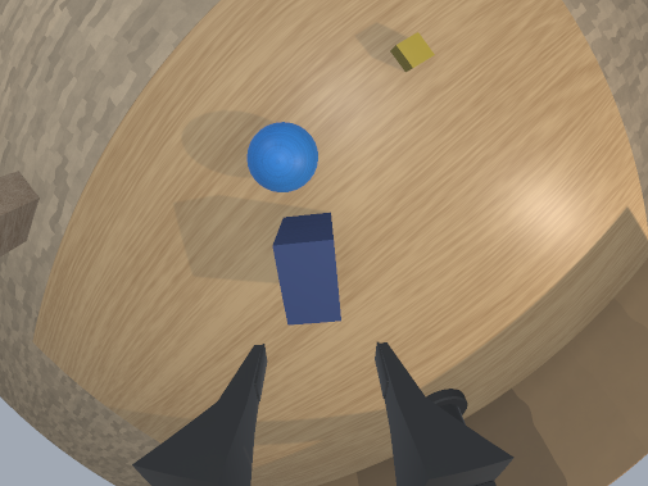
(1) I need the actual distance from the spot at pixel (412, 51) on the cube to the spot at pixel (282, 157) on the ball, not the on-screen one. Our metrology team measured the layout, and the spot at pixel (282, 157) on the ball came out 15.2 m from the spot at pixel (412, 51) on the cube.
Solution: I think there's been a mix-up: it looks like 15.2 cm, not 15.2 m.
